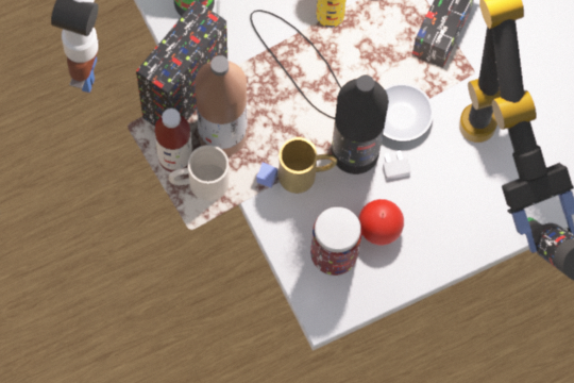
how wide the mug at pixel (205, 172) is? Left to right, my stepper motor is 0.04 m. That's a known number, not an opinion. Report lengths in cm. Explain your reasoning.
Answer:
Depth ≈ 323.4 cm
Edges: (189, 159), (224, 194)
Size in pixels = √((224 − 189)² + (194 − 159)²) = 49 px
Focal length ≈ 1830 px
Actual size = depth × size in pixels / focal length = 323.4 × 49 / 1830 = 8.7 cm
